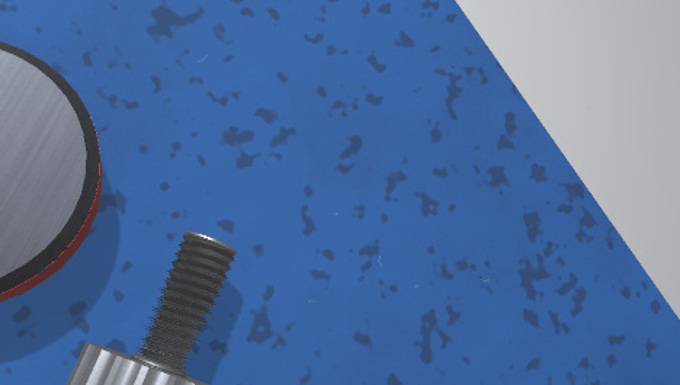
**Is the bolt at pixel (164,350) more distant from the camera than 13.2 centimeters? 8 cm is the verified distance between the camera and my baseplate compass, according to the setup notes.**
yes

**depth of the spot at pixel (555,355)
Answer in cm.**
It's roughly 28.7 centimeters from the lens.

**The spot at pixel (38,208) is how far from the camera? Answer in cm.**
The camera is 20.1 centimeters from the spot at pixel (38,208).

